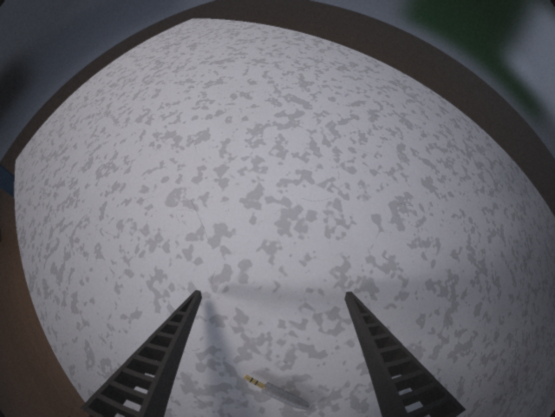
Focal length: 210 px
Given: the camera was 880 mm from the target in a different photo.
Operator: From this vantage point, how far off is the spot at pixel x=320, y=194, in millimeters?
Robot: 155 mm.
